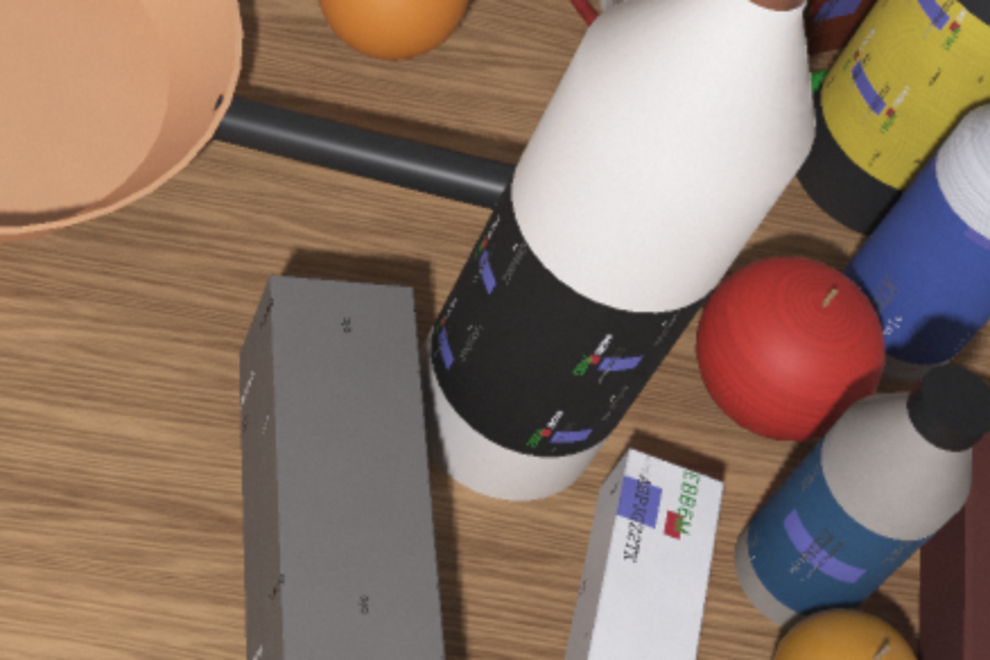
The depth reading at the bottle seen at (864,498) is 78.3 centimeters.
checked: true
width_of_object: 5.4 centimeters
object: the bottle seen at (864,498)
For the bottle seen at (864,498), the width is 5.4 centimeters.
